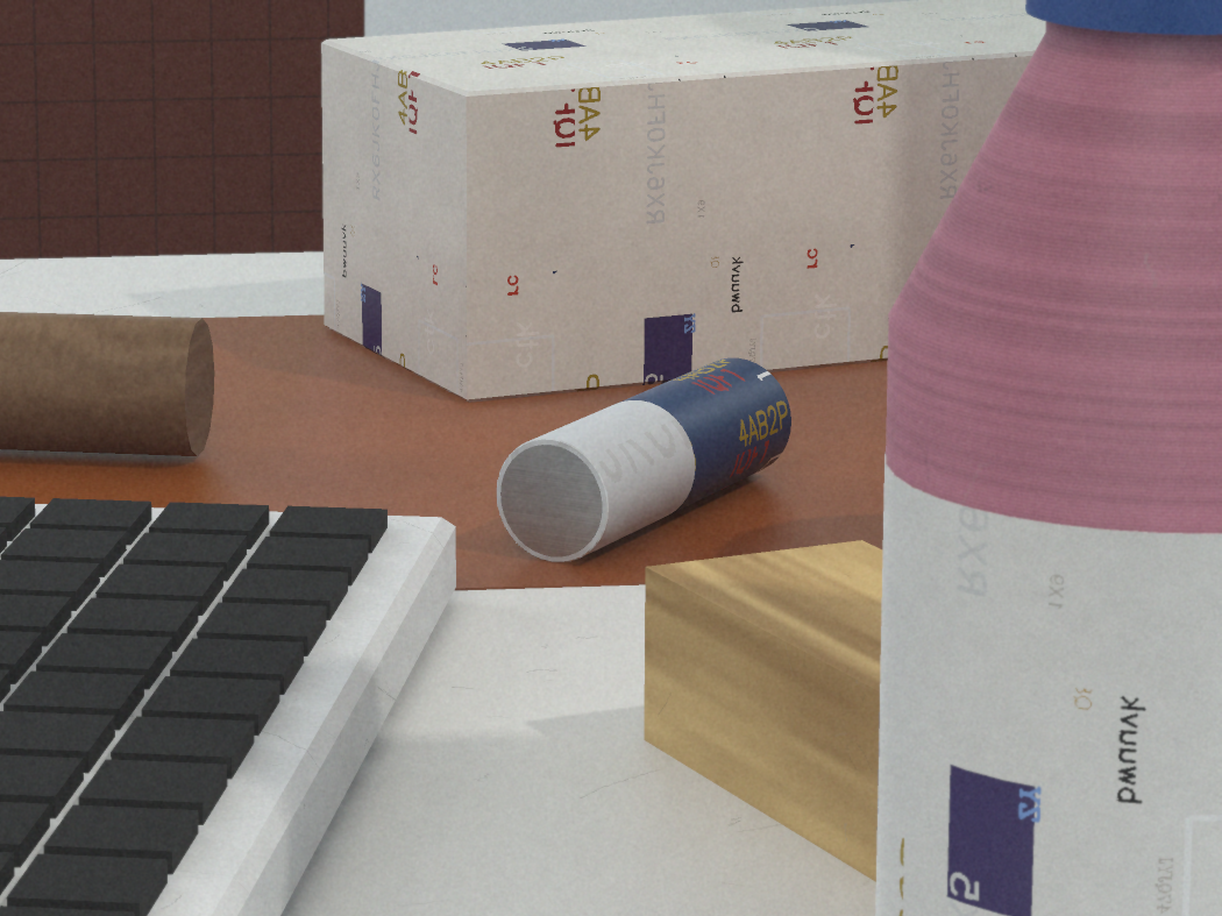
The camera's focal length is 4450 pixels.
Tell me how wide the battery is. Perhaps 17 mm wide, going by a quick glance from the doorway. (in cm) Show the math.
Distance ≈ 74.6 cm
Edges: (619, 403), (668, 513)
Apparent span = sqrt((668 - 619)^2 + (513 - 403)^2) = 120 px
Real span = distance * apparent span / focal length = 74.6 * 120 / 4450 = 2.0 cm
